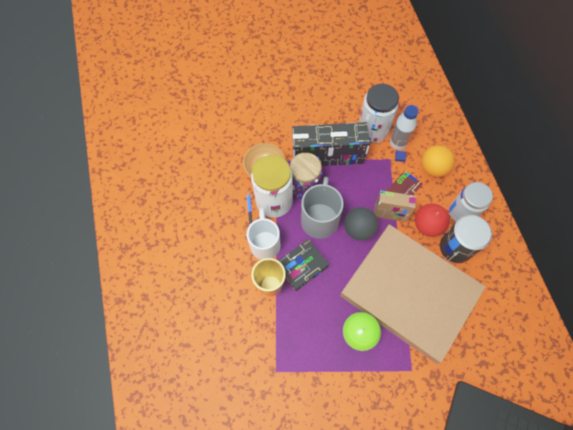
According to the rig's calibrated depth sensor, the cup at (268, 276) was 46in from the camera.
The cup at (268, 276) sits 46in from the camera.
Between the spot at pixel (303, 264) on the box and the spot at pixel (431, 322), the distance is 13.4in.
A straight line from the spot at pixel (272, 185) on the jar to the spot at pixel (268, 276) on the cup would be 9.8in long.
